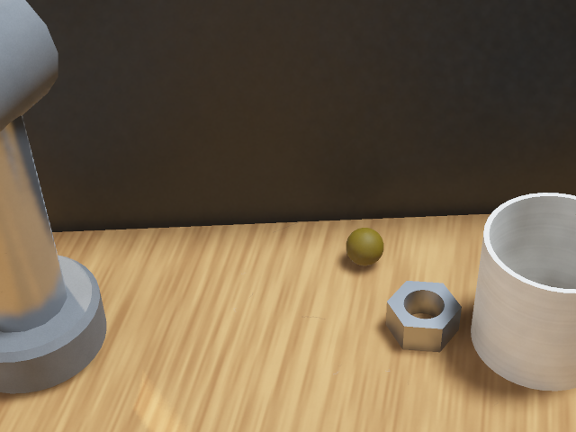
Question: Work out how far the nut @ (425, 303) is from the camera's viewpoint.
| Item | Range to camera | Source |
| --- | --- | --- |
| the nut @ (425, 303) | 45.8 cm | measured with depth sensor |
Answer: 45.8 cm.

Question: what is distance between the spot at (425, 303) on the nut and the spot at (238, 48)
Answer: About 15 cm.

